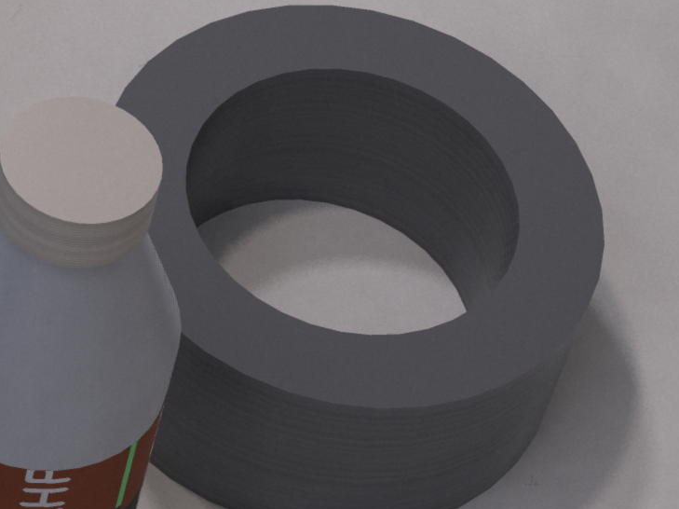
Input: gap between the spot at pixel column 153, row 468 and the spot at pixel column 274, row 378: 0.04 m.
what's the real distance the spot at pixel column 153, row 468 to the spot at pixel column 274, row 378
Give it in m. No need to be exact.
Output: 0.04 m
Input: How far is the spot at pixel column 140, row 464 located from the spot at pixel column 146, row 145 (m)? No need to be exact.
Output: 0.06 m
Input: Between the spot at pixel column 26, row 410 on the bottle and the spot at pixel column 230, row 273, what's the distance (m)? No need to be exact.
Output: 0.13 m
